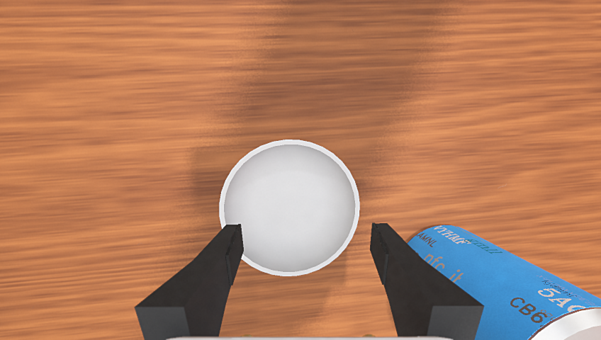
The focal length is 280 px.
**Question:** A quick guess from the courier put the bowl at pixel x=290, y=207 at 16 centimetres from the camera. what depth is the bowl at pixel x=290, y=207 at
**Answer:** 19.9 centimetres

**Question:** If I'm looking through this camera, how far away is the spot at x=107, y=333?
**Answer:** 20.3 centimetres

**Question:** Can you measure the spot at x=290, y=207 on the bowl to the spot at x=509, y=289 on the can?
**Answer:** 13 centimetres

